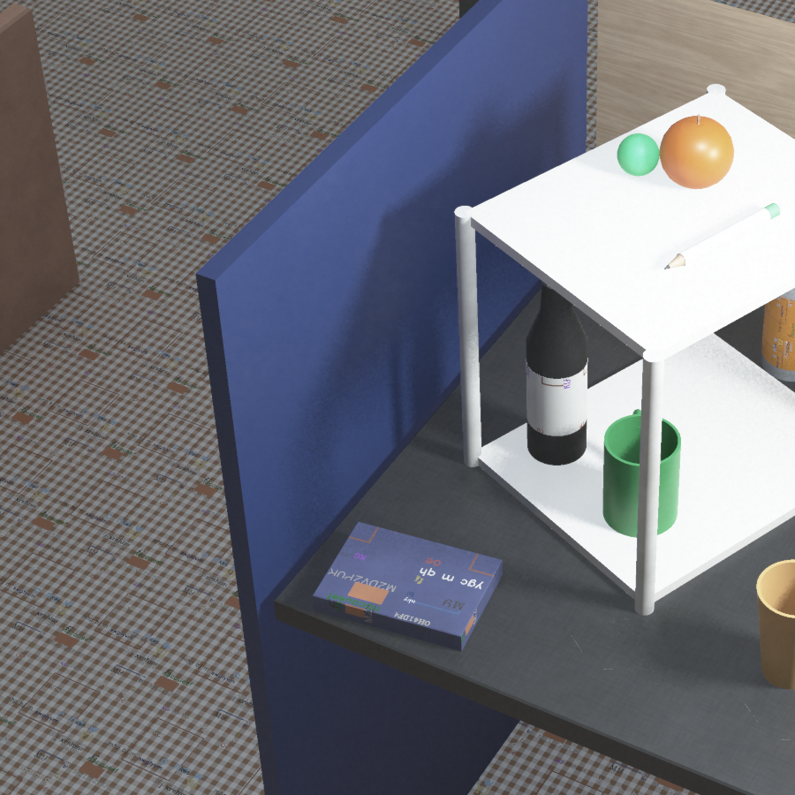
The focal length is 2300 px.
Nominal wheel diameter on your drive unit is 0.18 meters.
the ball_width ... 0.04 meters
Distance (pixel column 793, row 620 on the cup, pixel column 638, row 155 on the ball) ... 0.45 meters
